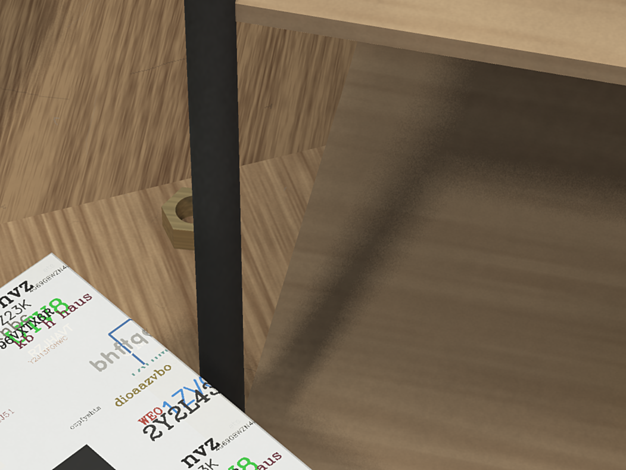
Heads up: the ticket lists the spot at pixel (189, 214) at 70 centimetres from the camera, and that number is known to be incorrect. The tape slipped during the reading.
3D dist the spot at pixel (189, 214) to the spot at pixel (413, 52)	9 centimetres
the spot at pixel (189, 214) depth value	78 centimetres
